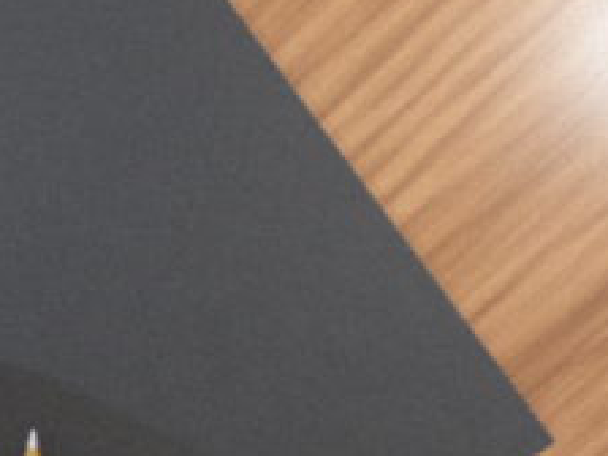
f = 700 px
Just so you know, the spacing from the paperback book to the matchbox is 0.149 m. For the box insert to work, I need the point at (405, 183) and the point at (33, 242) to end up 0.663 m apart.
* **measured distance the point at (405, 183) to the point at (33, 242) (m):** 0.135
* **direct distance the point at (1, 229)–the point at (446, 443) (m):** 0.179
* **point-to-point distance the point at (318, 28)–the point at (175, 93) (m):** 0.054
